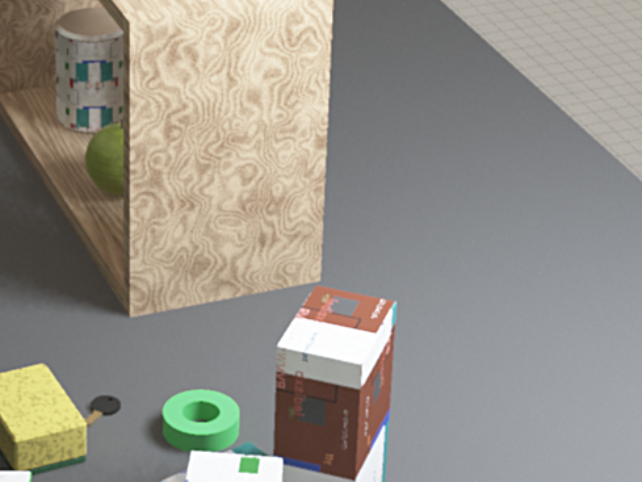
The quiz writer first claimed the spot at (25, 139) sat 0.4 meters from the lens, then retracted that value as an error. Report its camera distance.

2.3 meters

